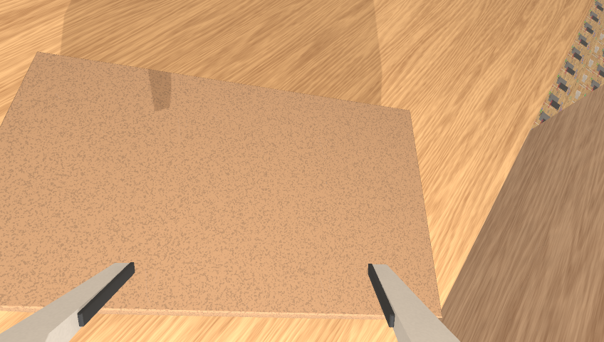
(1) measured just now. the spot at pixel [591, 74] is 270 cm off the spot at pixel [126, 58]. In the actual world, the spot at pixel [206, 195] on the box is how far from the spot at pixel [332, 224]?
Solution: 7.6 cm
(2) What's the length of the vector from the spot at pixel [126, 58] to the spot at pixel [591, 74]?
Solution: 270 cm
